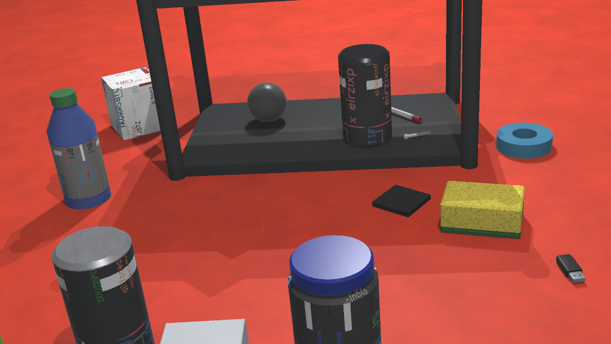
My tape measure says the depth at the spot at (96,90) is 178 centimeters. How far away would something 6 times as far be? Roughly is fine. It works out to 1068 centimeters.
